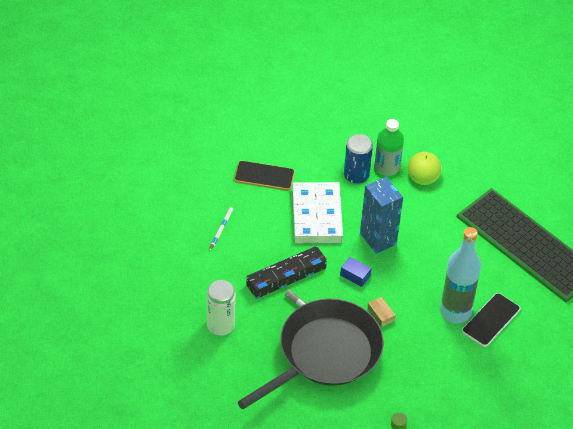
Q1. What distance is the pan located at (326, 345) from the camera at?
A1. 4.03 m.

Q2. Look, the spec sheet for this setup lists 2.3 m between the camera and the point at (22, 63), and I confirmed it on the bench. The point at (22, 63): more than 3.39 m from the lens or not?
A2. Nope.

